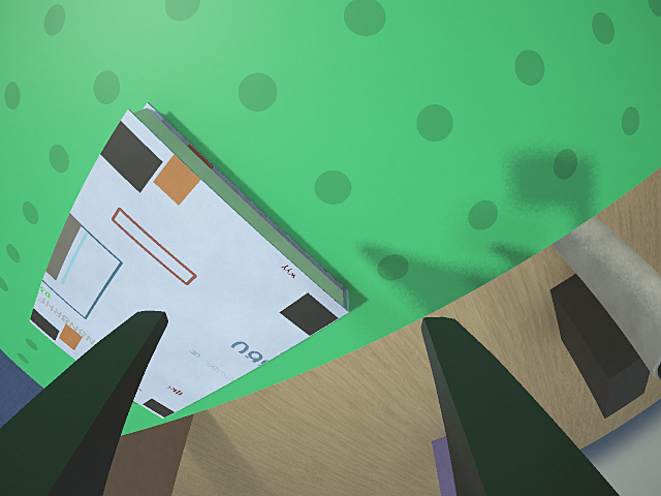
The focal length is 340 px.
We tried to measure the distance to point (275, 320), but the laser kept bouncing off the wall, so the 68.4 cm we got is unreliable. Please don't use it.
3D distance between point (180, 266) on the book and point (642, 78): 28.1 cm
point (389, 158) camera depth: 15.1 cm
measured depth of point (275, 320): 17.9 cm
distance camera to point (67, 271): 16.5 cm
